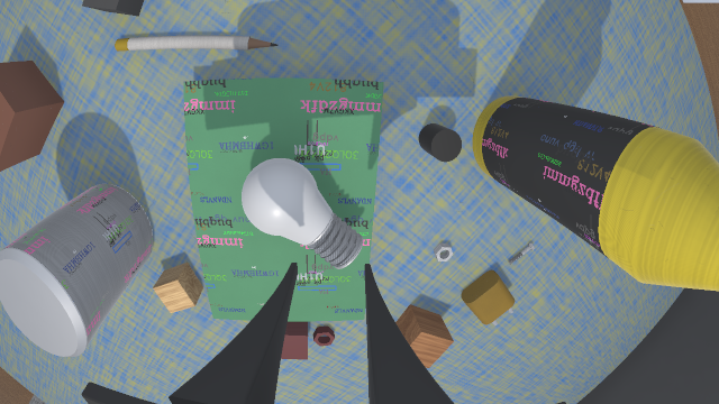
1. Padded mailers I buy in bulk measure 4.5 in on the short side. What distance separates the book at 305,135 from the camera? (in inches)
7.4 in.
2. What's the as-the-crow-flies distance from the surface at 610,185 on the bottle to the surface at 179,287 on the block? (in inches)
10.2 in.
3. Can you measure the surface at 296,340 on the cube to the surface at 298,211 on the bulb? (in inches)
4.9 in.
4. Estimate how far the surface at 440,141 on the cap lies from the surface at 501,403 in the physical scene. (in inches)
15.3 in.
